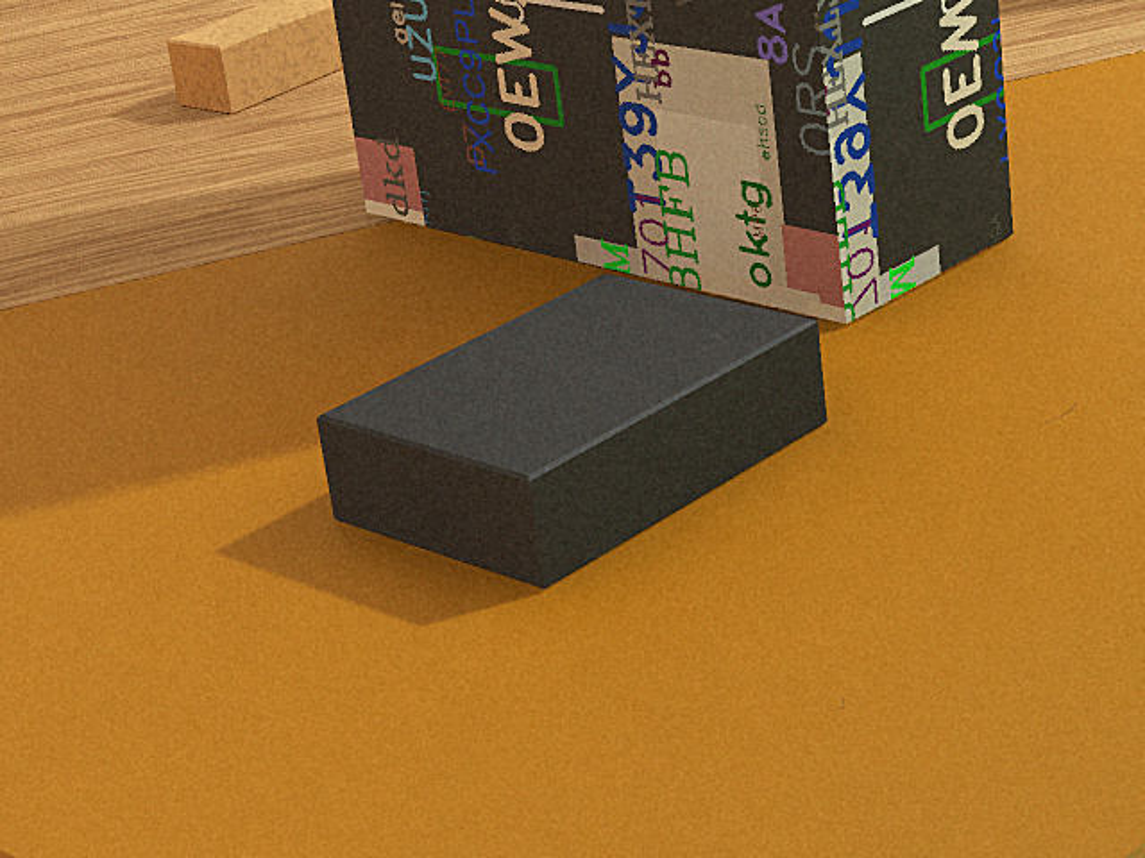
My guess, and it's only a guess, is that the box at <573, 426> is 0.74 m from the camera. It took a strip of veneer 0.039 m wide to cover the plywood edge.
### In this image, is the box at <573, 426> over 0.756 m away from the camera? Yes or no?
no

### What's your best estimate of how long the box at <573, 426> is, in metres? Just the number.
0.098

